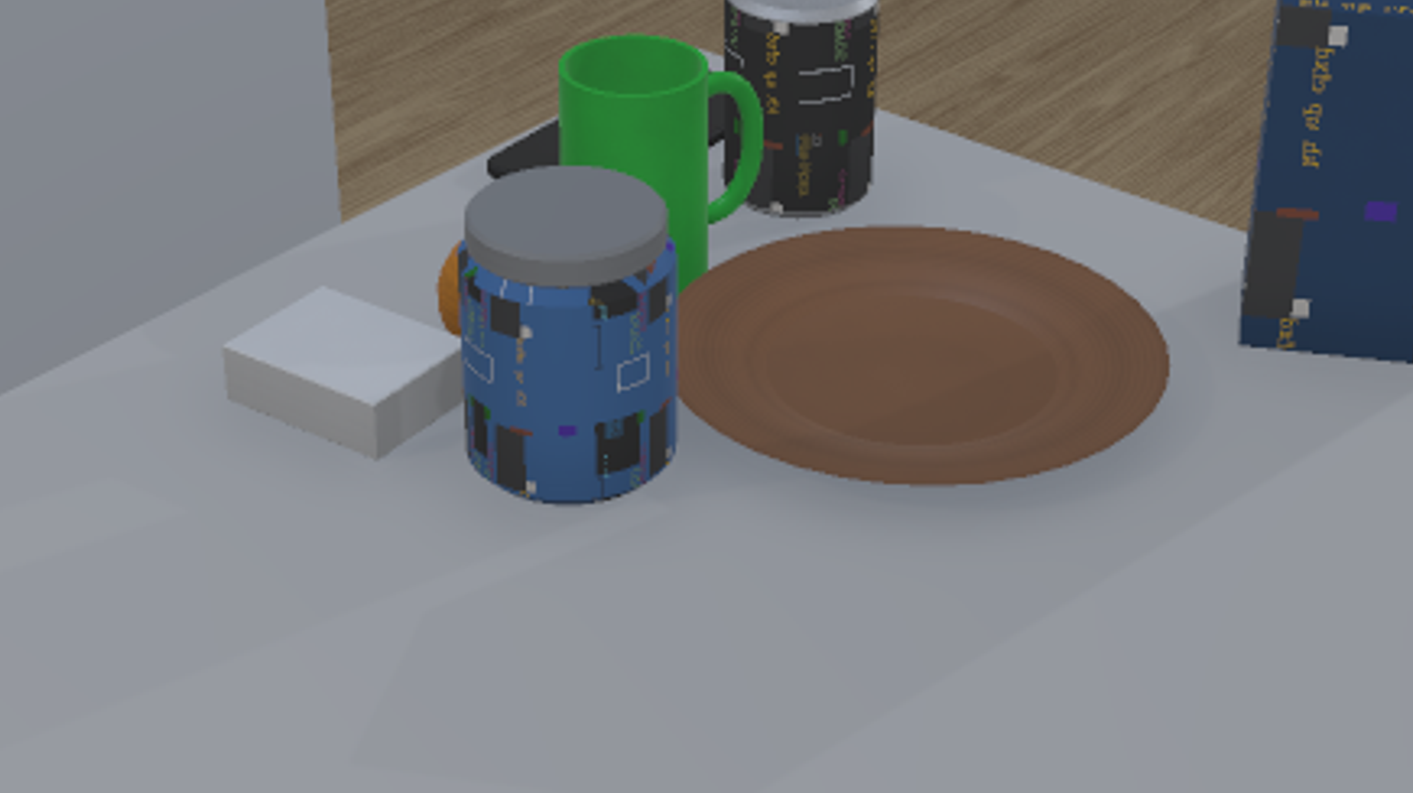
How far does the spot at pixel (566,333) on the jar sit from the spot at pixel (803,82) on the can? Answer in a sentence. From the spot at pixel (803,82) on the can to the spot at pixel (566,333) on the jar it is 27.3 cm.
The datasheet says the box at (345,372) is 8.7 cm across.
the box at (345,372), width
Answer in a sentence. The true width of the box at (345,372) is 8.7 cm.
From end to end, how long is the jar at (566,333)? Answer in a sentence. The overall length of the jar at (566,333) works out to 12.4 cm.
